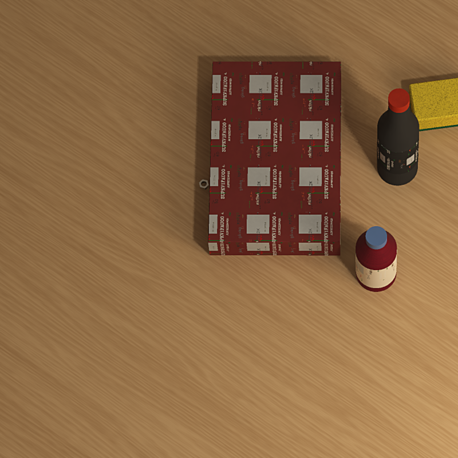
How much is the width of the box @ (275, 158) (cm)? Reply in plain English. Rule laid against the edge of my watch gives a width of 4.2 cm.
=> The span of the box @ (275, 158) from edge to edge is 19 cm.
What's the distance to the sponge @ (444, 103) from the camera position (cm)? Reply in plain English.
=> Relative to the camera, the sponge @ (444, 103) sits at a depth of 422 cm.
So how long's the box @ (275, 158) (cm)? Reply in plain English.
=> The true length of the box @ (275, 158), not its pixel size, is 30 cm.
